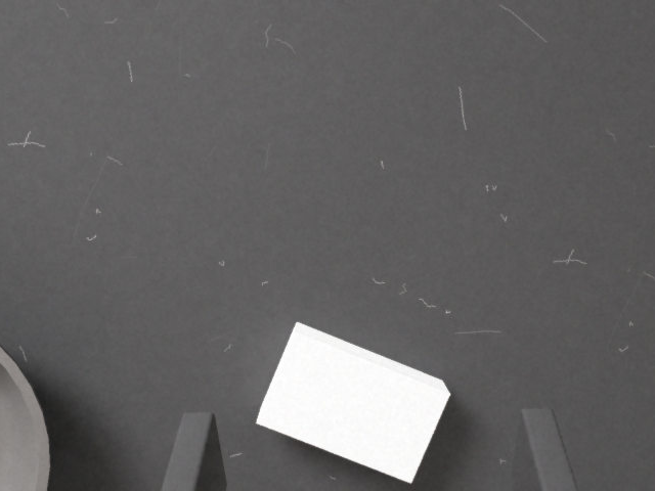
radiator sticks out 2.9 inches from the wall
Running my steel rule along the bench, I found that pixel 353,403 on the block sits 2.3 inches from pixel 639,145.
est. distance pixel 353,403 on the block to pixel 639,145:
2.3 inches.
